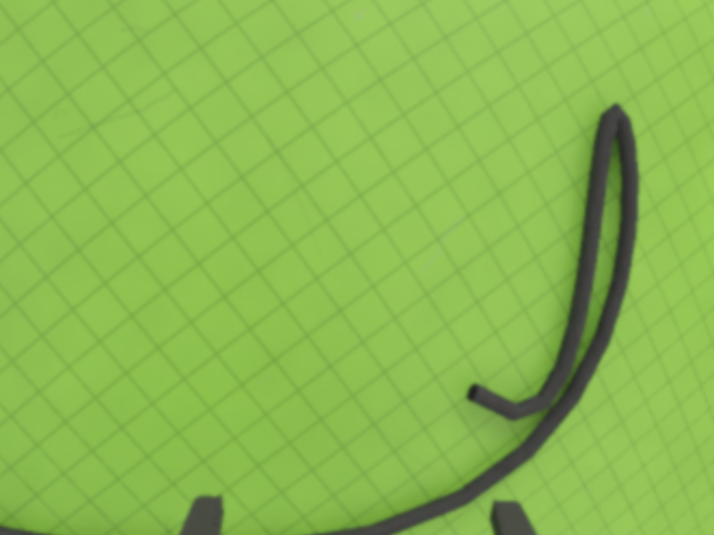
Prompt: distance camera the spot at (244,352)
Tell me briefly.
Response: 20.3 cm from the camera.

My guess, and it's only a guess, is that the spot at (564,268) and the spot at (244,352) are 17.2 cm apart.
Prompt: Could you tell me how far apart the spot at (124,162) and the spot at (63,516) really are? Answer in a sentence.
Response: I'd say 11 cm.

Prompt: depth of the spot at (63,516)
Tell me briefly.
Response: Depth: 19.7 cm.

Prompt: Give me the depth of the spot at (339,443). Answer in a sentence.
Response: It's about 21.5 cm away.

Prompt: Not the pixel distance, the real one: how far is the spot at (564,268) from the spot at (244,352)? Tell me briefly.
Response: Around 10.6 cm, point to point.

